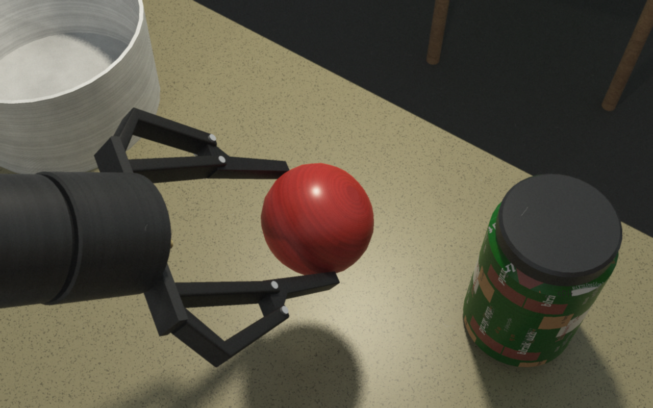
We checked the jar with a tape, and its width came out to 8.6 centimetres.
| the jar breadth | 8.6 centimetres |
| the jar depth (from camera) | 51.8 centimetres |
